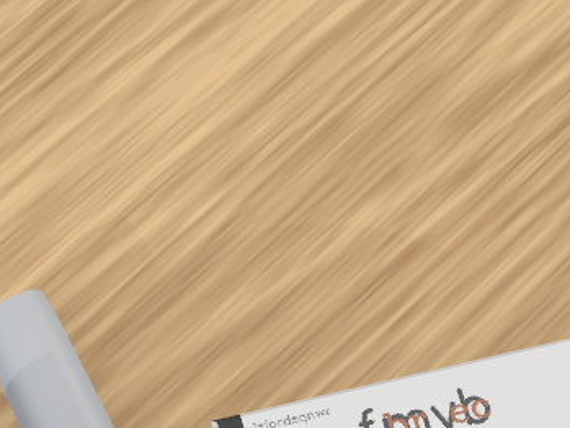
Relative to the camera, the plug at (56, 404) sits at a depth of 34 centimetres.
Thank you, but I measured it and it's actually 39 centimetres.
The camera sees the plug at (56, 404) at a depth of 39 centimetres.
